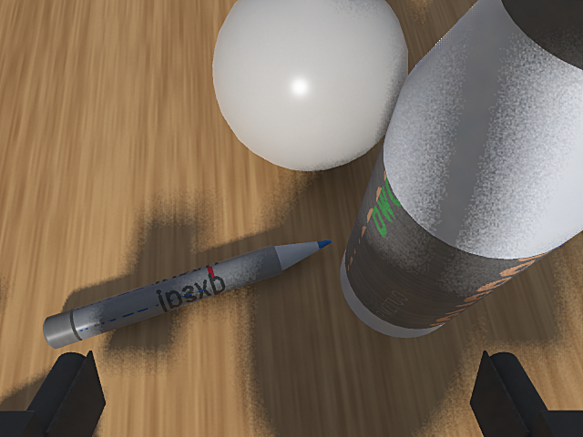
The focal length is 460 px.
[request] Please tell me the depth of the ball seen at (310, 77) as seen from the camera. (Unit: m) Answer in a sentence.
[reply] Along the camera's viewing axis, the ball seen at (310, 77) is 0.131m out.
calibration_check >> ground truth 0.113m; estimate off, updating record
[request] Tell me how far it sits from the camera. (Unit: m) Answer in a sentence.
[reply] The scene depth at the ball seen at (310, 77) is 0.113m.
